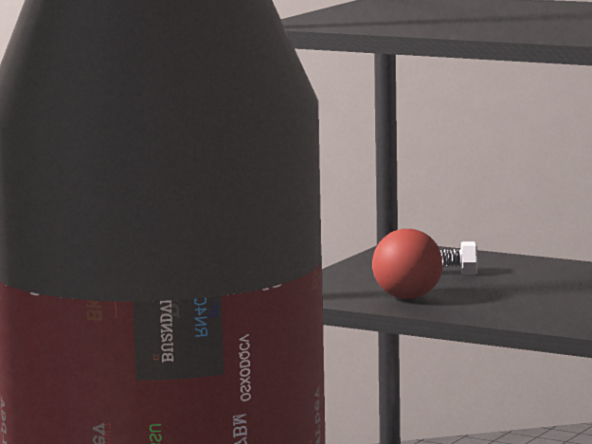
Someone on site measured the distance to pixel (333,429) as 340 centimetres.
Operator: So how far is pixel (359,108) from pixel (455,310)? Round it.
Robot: 160 centimetres
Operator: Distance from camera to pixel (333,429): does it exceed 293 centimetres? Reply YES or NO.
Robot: YES
